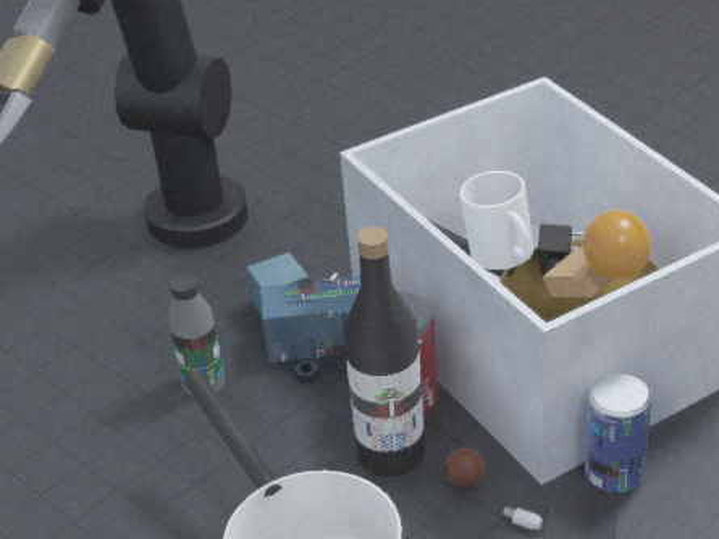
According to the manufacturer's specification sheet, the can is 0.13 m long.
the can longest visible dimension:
0.13 m
